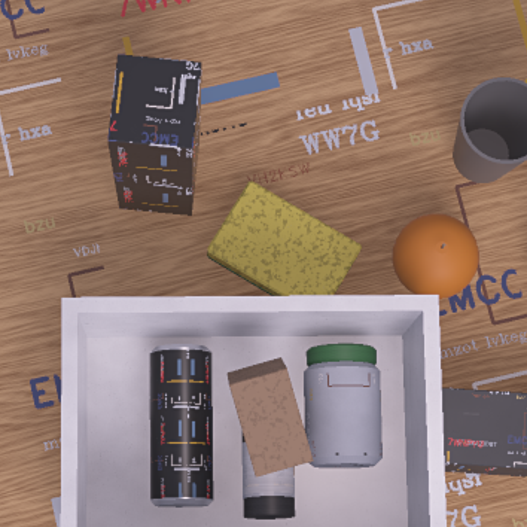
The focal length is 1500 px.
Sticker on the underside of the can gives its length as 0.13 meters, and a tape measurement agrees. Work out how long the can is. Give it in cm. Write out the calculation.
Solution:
True size ~ 13.0 cm (as stated)
No estimate is needed, so the answer is 13.0 cm.
